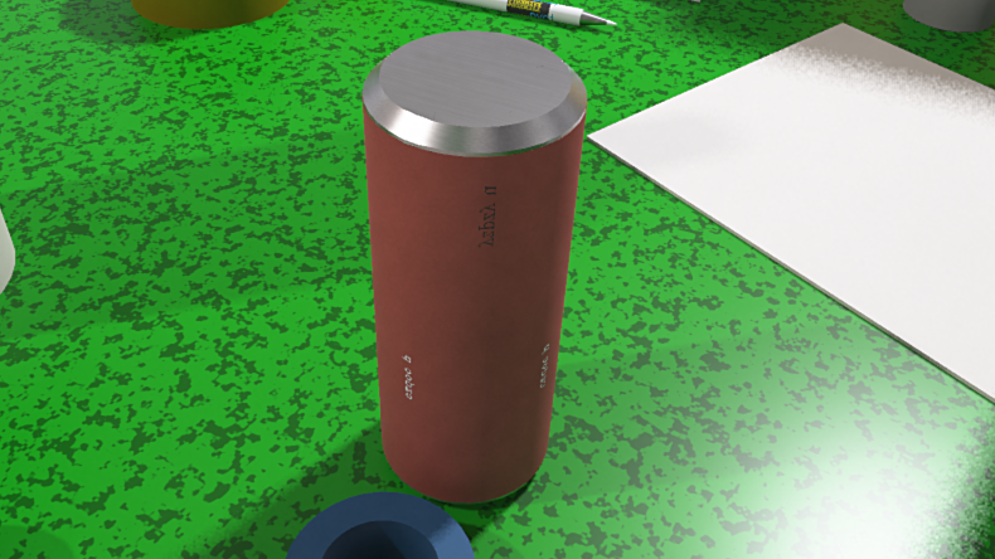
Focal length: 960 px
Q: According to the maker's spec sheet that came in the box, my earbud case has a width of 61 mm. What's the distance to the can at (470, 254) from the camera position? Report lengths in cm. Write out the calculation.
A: Real size ≈ 5.0 cm
Edges: (373, 273), (568, 261)
Size in pixels = √((568 − 373)² + (273 − 261)²) = 195 px
Distance from the camera = focal length × real size / size in pixels = 960 × 5.0 / 195 = 24.6 cm
